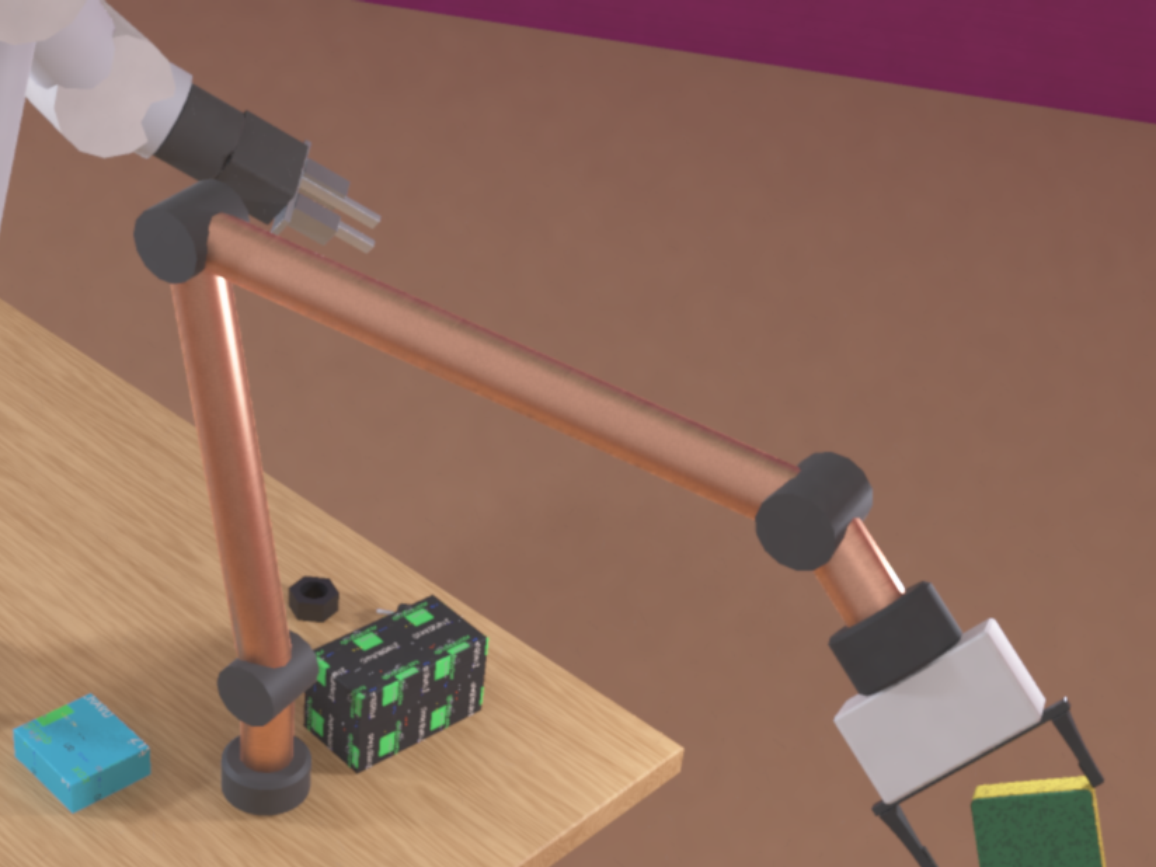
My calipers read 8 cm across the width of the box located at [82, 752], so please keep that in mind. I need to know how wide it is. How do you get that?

Physical size ≈ 8.0 cm (as stated)
There's nothing to calculate: the width is 8.0 cm.
